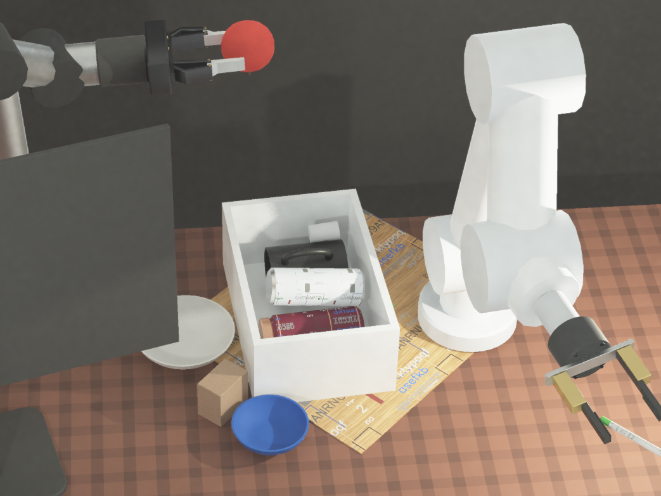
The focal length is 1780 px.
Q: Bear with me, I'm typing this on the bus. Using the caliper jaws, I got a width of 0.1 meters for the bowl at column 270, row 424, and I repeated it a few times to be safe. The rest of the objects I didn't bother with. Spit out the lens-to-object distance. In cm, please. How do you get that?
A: True size = 10.0 cm (given)
Edges: (231, 424), (308, 424)
Apparent size = 308 − 231 = 77 px
Distance = focal length × true size ÷ apparent size = 1780 × 10.0 ÷ 77 = 231.2 cm
